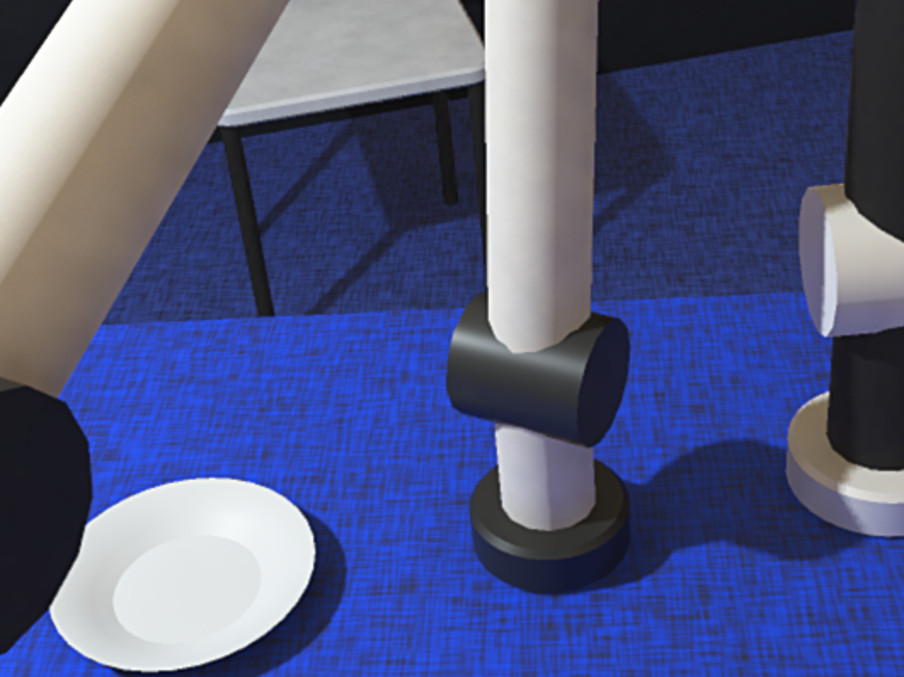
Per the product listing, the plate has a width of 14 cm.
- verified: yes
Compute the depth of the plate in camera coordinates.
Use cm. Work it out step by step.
Physical size ~ 14.0 cm, as given
Edge pixels: (53, 617), (310, 531)
Apparent size = sqrt((310 - 53)**2 + (617 - 531)**2) = 271 px
Focal length ~ 1470 px
Distance from the camera = focal length * physical size / apparent size = 1470 * 14.0 / 271 = 75.9 cm
